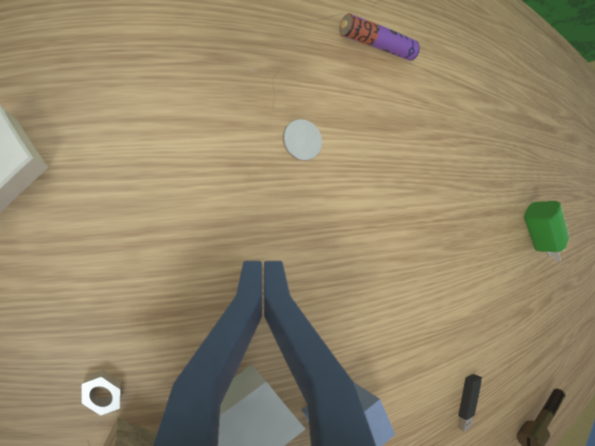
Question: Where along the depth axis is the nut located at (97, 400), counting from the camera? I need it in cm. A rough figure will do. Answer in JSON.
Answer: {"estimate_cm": 11}

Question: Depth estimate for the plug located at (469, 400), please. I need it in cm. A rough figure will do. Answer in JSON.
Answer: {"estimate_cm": 21}

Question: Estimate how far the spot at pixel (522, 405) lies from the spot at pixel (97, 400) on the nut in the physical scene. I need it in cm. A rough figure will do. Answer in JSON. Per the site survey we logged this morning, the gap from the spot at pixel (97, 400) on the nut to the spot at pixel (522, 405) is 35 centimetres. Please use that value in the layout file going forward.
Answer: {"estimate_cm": 35}

